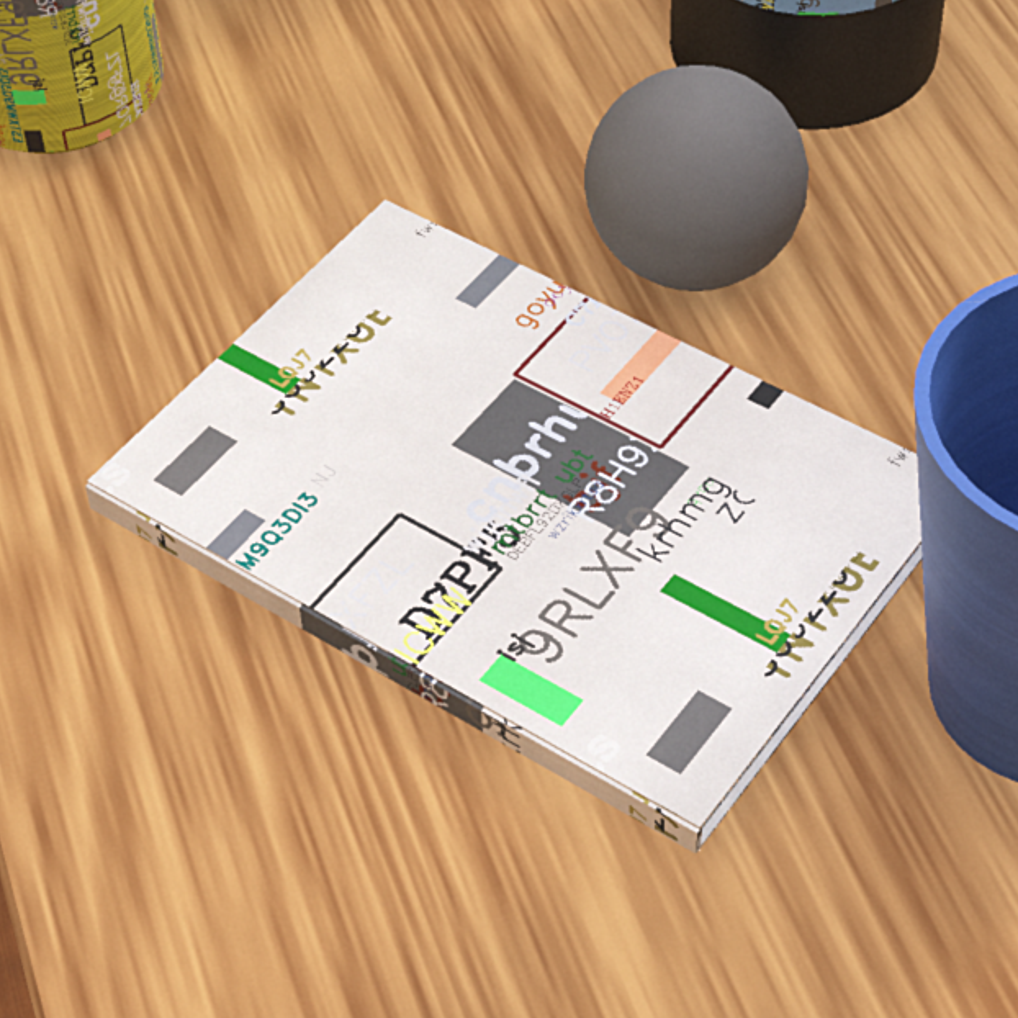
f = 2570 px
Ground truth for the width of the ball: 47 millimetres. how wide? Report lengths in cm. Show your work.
True size = 4.7 cm (from the question)
So the width is 4.7 cm.
